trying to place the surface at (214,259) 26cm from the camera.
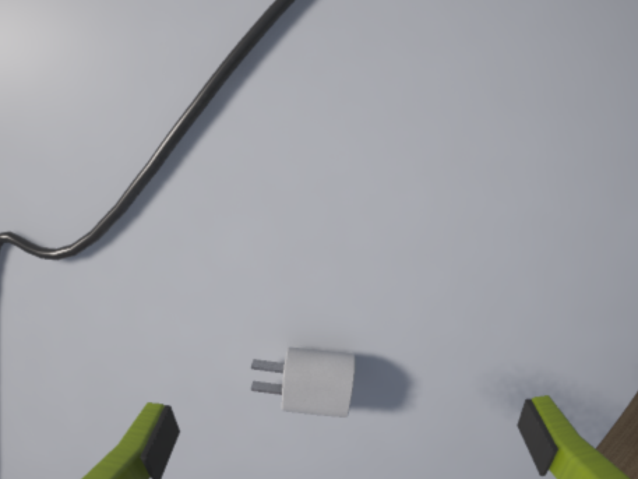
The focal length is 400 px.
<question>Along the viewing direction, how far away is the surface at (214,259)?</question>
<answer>The camera sees the surface at (214,259) at a depth of 17.3cm.</answer>
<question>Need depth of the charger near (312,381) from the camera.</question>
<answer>The depth of the charger near (312,381) is 16.3cm.</answer>
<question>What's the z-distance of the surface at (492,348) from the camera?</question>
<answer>The surface at (492,348) is at a depth of 17.9cm.</answer>
